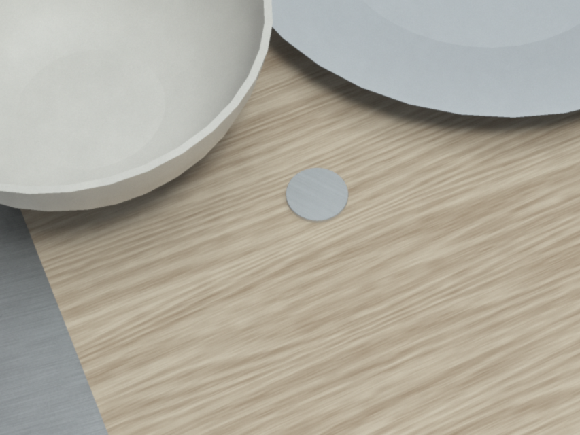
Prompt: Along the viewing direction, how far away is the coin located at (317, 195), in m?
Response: about 0.413 m

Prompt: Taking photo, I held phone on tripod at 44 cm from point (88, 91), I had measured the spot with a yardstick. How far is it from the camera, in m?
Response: 0.44 m

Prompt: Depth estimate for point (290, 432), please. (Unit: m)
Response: about 0.366 m

